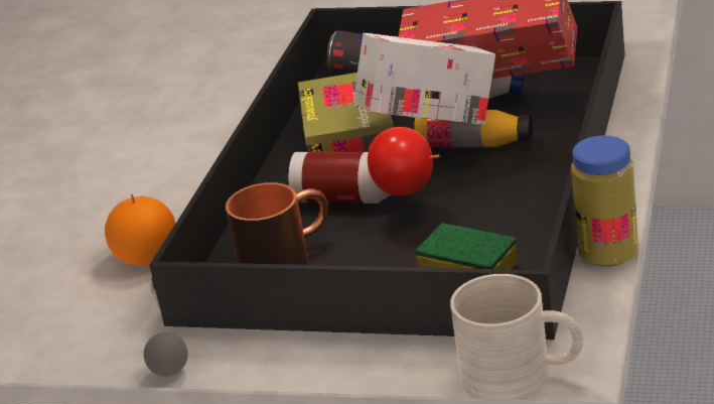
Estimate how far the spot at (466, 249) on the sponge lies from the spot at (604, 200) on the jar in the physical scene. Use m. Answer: Estimated: 0.15 m.
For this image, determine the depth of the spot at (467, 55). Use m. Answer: Its depth is about 1.76 m.
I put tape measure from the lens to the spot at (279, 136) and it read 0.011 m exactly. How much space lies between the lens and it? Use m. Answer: It looks closer to 1.96 m, so I'd double-check that 0.011 m.
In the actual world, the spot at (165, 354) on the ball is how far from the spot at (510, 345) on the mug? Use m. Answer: It's about 0.34 m.
